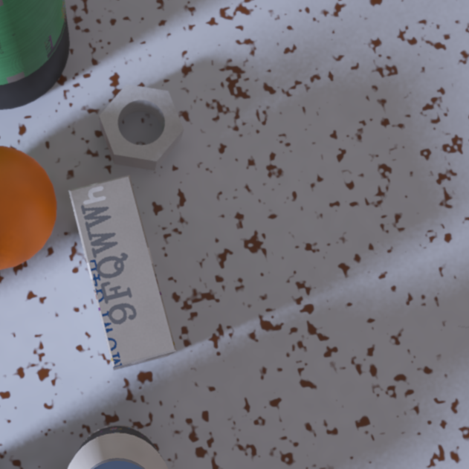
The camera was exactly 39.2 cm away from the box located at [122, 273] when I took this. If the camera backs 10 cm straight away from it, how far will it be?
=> 49.2 cm
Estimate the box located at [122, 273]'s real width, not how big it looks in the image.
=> ~2.8 cm
